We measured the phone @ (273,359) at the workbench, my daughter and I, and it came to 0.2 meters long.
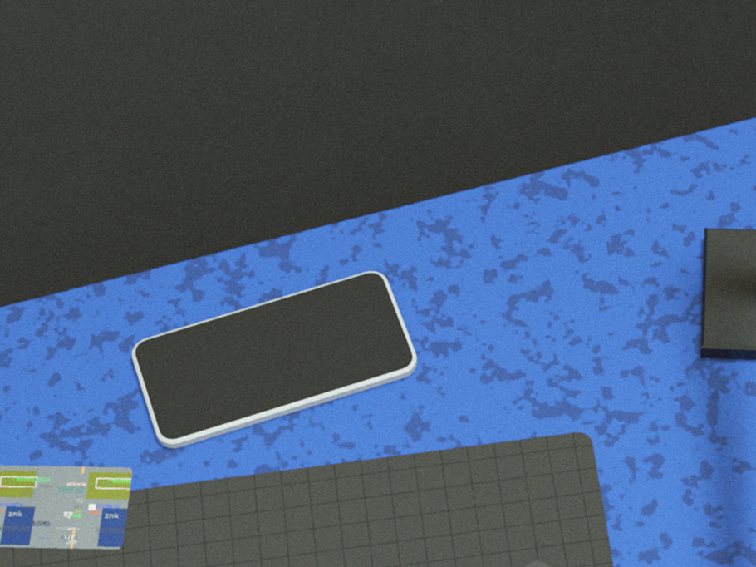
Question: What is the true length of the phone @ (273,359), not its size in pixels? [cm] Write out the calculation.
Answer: True size = 20.0 cm (as stated)
Answer: 20.0 cm
